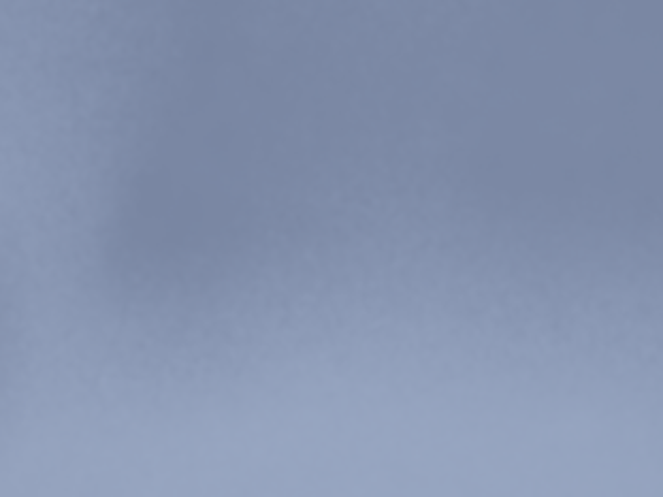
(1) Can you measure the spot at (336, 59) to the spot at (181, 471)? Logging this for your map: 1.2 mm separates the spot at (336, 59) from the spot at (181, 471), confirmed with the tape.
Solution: 1.2 mm can't be right. It looks like about 60 mm.
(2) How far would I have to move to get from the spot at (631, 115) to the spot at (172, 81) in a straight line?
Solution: 63 mm
